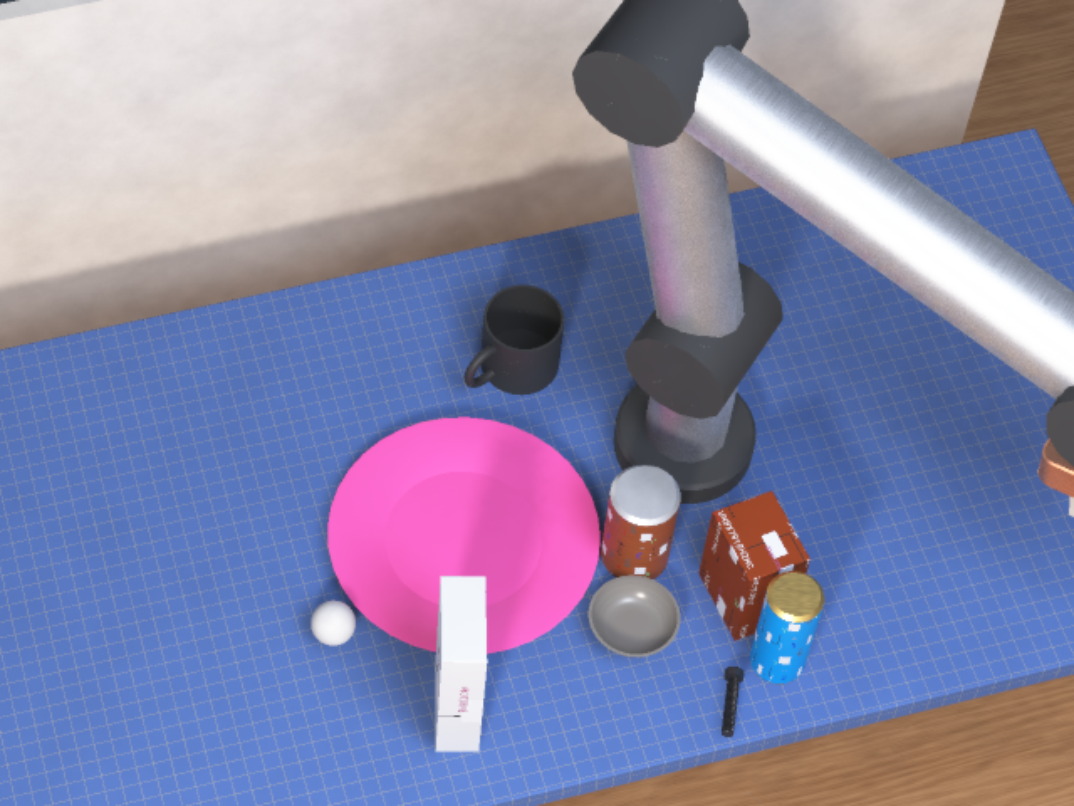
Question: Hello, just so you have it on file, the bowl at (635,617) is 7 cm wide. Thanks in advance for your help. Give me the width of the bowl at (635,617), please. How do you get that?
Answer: Physical size ≈ 7.0 cm (given)
Answer: 7.0 cm
